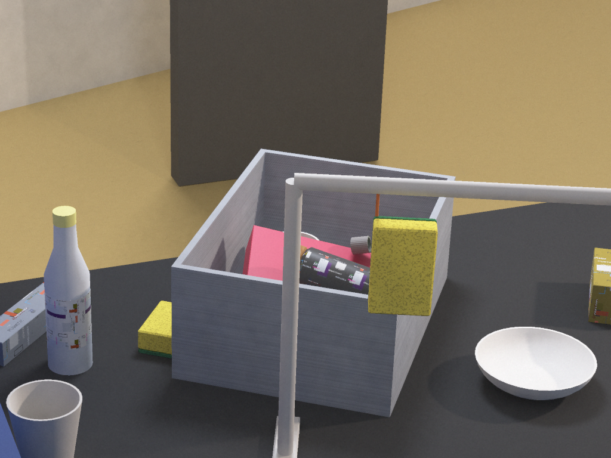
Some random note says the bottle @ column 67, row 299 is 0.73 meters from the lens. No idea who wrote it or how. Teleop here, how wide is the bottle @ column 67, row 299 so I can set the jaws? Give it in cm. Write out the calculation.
Distance from the camera ≈ 201.6 cm
Opposite edges: (44, 291), (89, 289)
Span in the image = √((89 − 44)² + (291 − 289)²) = 45 px
Focal length ≈ 1530 px
Actual span = distance from the camera × span in the image ÷ focal length = 201.6 × 45 ÷ 1530 = 5.9 cm
